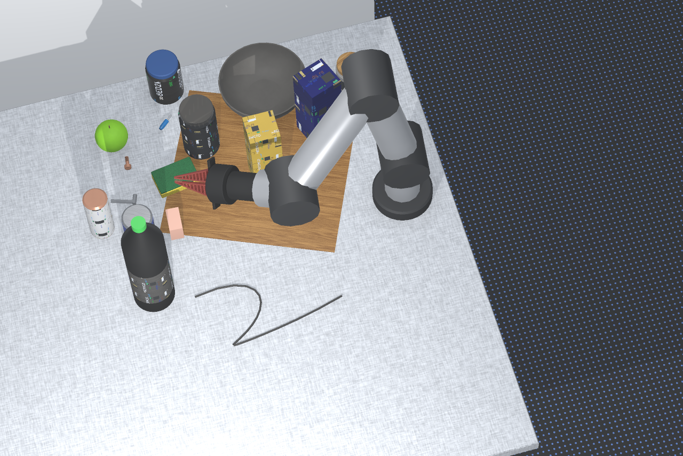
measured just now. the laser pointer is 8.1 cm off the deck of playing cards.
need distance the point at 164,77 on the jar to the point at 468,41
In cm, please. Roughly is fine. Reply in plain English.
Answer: Going straight from the point at 164,77 on the jar to the point at 468,41 covers 147 cm.
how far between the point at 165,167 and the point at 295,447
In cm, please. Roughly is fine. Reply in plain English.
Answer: The Euclidean distance from the point at 165,167 to the point at 295,447 measures 71 cm.
